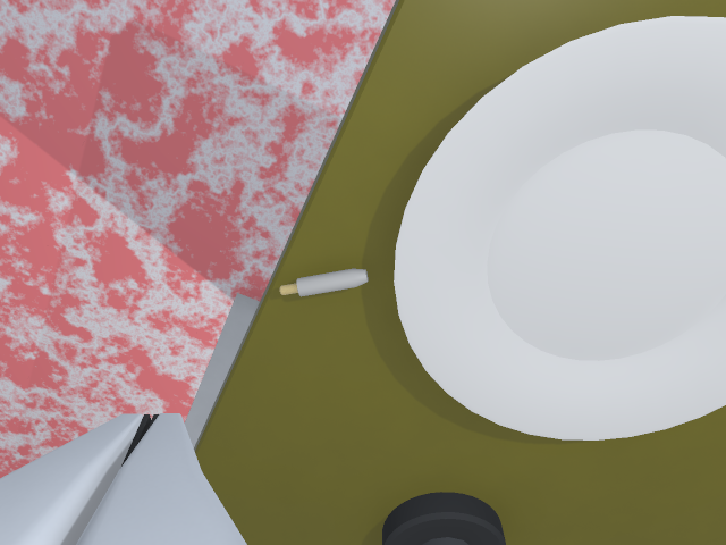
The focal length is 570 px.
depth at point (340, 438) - 38.2 centimetres
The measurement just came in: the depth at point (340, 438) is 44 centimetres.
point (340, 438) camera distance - 44 centimetres
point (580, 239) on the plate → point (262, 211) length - 82.3 centimetres
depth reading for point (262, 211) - 109.8 centimetres
